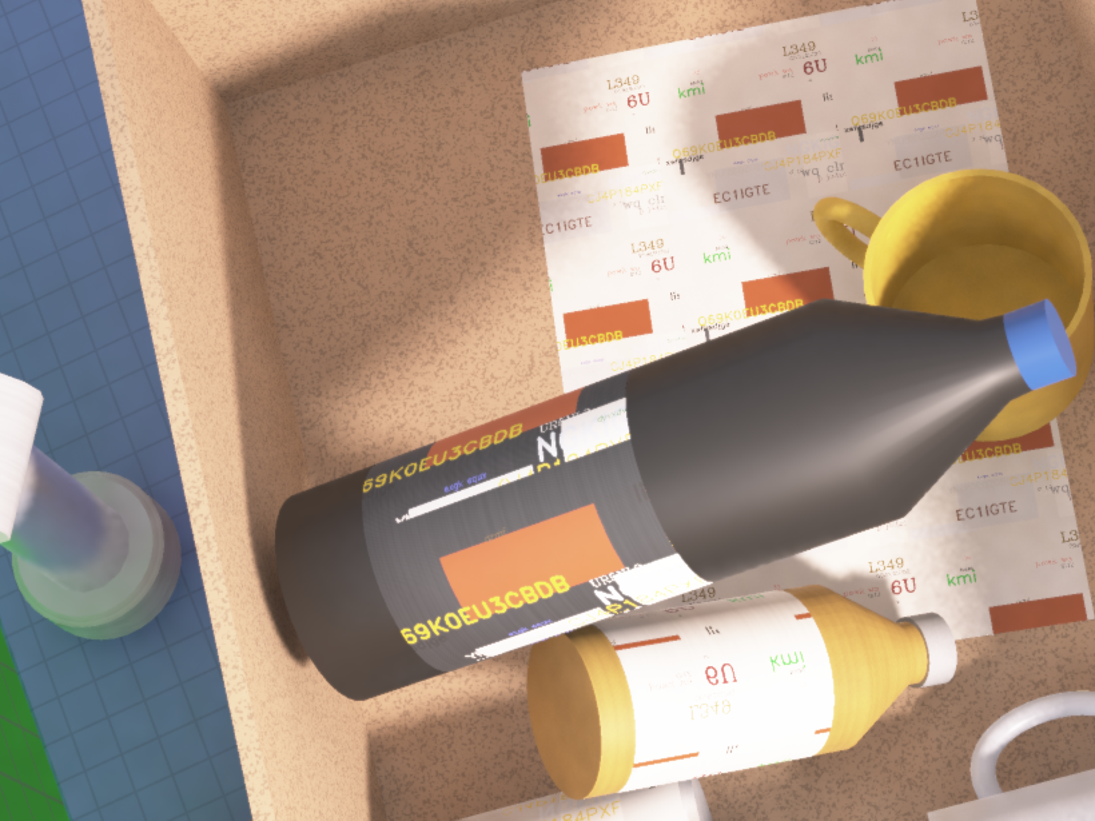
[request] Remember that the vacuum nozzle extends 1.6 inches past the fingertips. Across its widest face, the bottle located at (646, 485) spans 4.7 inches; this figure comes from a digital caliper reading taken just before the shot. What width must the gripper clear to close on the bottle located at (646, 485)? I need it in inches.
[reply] 4.7 inches
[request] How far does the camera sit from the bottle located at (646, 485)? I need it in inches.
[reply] 61.7 inches
